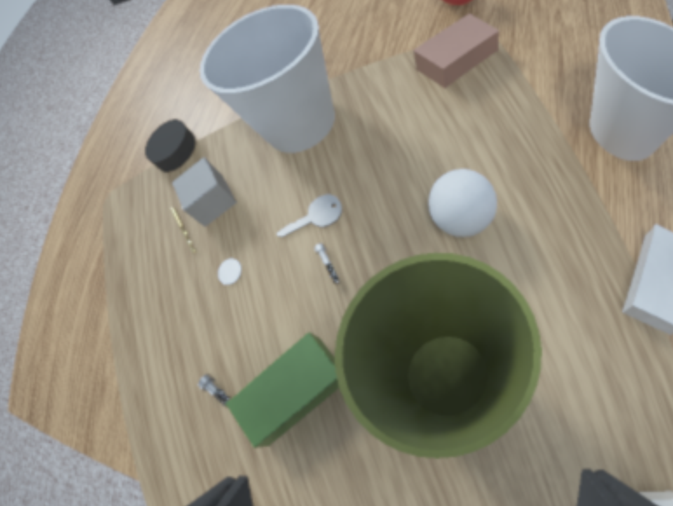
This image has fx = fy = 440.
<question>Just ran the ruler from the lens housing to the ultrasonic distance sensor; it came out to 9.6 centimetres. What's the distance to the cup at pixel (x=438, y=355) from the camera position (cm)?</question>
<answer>25.4 centimetres.</answer>
